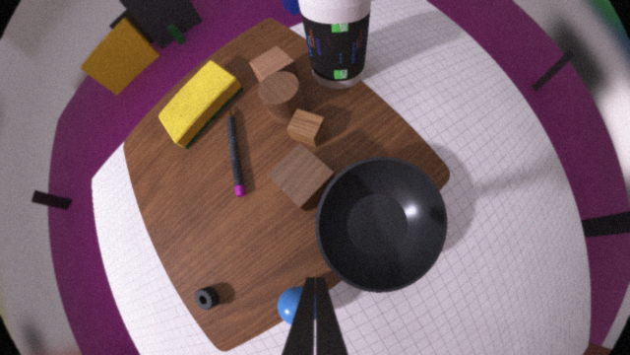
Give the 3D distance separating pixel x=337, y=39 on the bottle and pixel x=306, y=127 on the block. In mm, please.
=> Roughly 91 millimeters
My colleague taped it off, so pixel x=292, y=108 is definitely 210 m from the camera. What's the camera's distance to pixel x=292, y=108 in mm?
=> About 213 millimeters, going by the photo. Is 210 m a typo?
